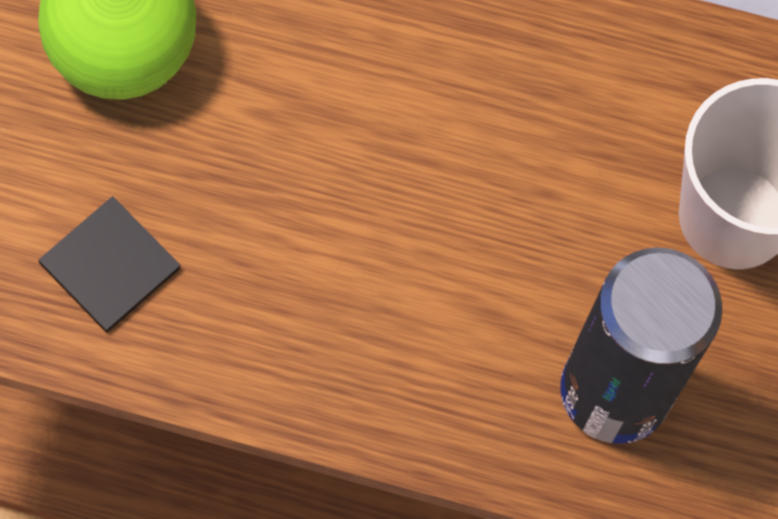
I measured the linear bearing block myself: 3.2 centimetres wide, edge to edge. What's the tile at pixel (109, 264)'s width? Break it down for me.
Depth ≈ 133.6 cm
Opposite edges: (72, 296), (146, 231)
Span in pixels = √((146 - 72)² + (296 - 231)²) = 98 px
Focal length ≈ 2770 px
Physical span = depth × span in pixels / focal length = 133.6 × 98 / 2770 = 4.7 cm
